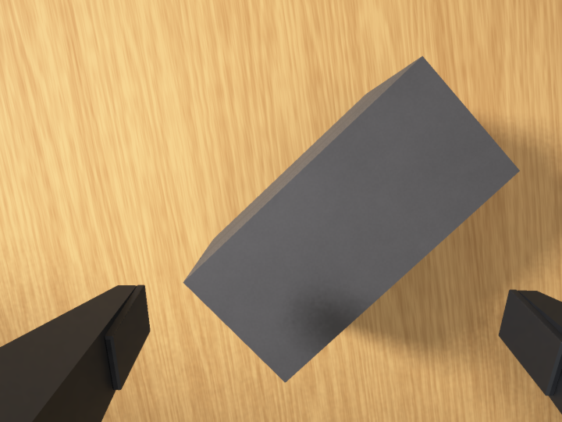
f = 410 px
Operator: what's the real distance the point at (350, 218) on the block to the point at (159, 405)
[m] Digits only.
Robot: 0.151
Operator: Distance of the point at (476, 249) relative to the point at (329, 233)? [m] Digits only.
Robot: 0.111
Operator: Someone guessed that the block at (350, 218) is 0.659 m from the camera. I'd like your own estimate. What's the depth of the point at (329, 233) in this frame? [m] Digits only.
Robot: 0.126
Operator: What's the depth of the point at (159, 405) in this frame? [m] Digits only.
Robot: 0.206
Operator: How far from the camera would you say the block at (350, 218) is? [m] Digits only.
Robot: 0.125
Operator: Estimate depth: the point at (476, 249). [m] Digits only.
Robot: 0.2
